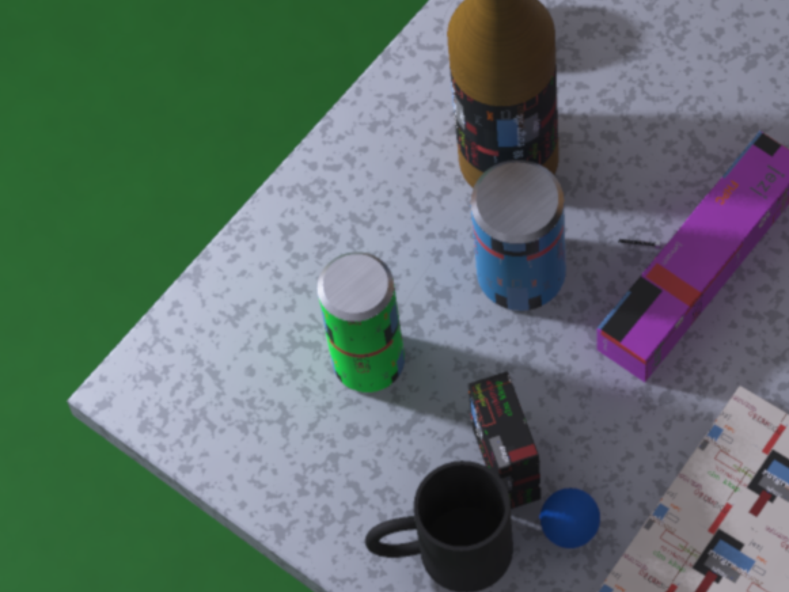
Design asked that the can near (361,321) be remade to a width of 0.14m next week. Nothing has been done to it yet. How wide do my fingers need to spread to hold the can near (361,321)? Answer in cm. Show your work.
Depth ≈ 211.2 cm
Edge pixels: (325, 328), (399, 316)
Span in pixels = √((399 - 325)² + (328 - 316)²) = 75 px
Focal length ≈ 3040 px
True span = depth · span in pixels / focal length = 211.2 · 75 / 3040 = 5.2 cm
